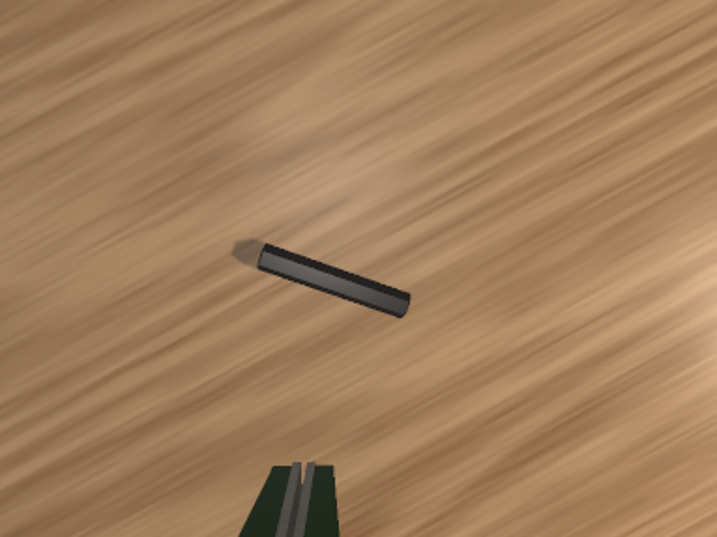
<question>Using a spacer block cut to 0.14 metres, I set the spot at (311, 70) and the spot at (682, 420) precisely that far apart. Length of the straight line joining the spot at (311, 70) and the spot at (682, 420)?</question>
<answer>0.14 metres</answer>
